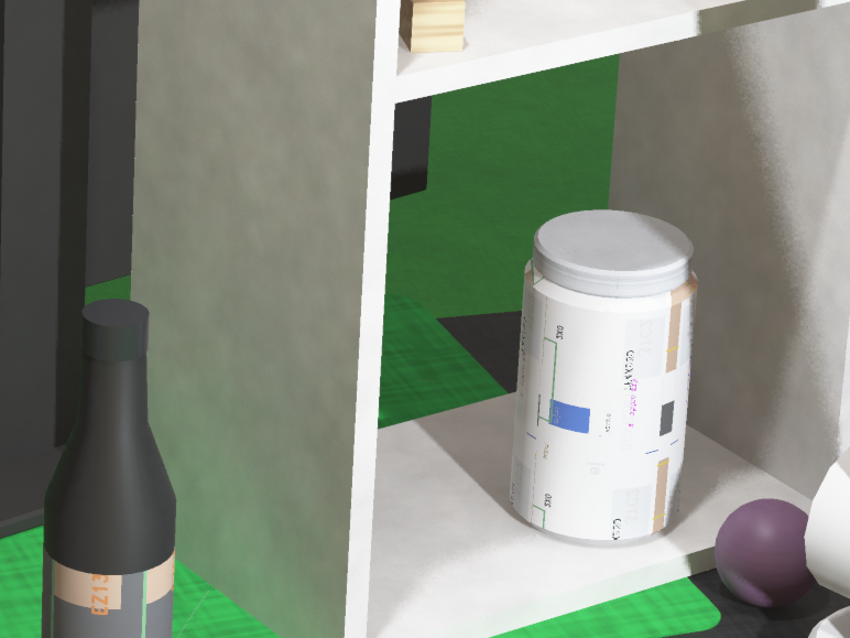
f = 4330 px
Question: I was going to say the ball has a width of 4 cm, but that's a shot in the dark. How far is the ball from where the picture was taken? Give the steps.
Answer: True size ≈ 4.6 cm
Opposite edges: (714, 558), (805, 549)
Apparent size = sqrt((805 - 714)^2 + (558 - 549)^2) = 91 px
Depth = focal length * true size / apparent size = 4330 * 4.6 / 91 = 218.9 cm
